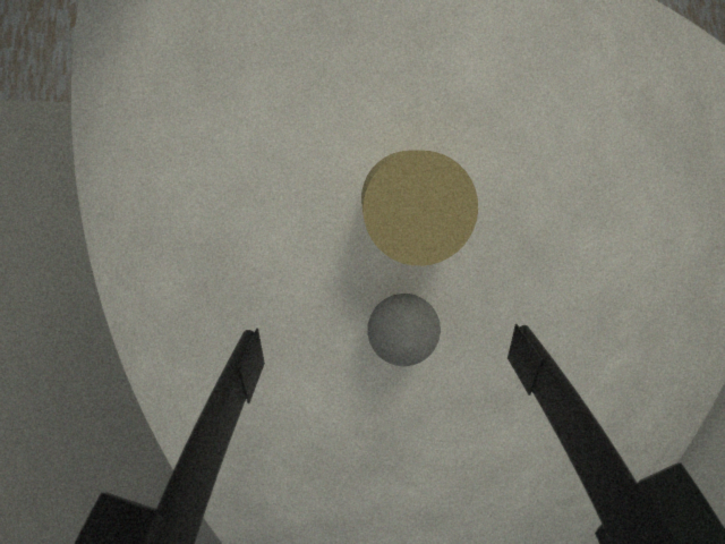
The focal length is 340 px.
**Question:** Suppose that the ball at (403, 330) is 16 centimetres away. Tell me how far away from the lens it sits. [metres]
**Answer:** 0.16 meters

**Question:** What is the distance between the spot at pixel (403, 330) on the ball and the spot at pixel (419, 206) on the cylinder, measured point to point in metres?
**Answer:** 0.059 meters

